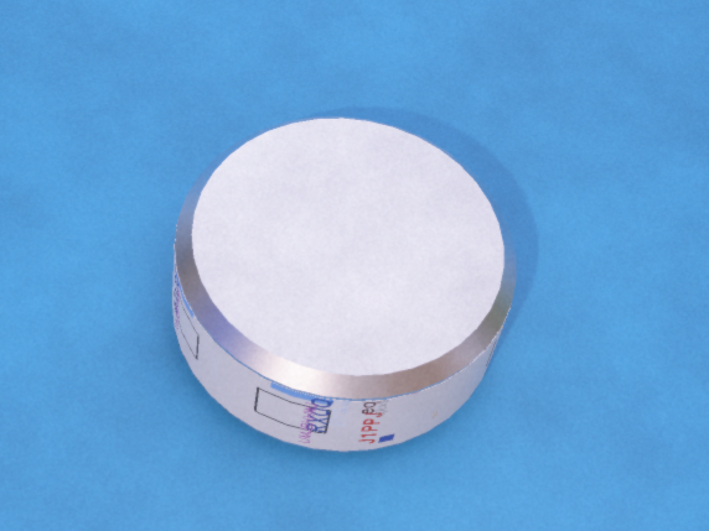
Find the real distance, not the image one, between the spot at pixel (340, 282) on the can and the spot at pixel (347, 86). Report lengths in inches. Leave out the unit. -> 3.9
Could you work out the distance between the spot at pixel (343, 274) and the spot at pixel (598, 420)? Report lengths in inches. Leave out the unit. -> 3.2
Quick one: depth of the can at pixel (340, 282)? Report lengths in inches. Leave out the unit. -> 14.3
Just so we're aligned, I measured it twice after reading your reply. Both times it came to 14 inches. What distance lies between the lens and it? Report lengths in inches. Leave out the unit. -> 14
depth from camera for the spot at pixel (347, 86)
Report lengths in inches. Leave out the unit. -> 17.2
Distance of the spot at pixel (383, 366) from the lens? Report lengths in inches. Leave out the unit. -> 13.5
